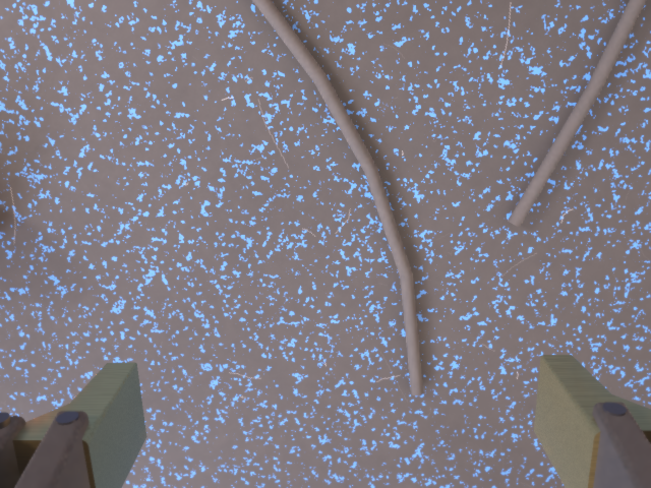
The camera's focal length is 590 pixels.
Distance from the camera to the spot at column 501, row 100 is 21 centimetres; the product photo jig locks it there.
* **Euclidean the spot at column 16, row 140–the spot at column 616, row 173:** 21.8 centimetres
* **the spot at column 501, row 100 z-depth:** 21 centimetres
